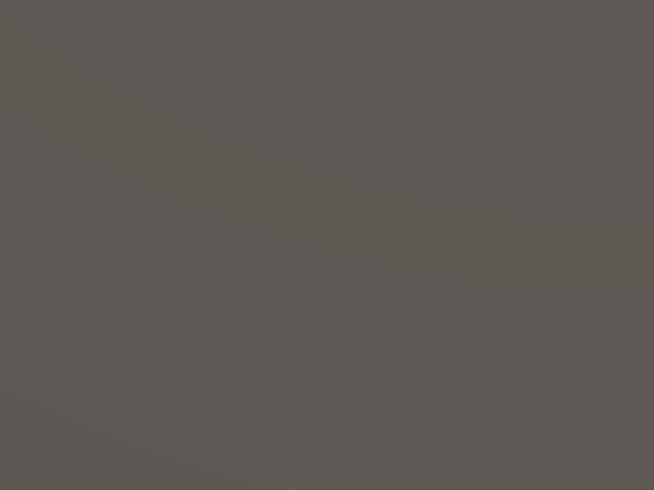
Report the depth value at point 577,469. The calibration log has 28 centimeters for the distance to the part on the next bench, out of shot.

Around 35 centimeters.

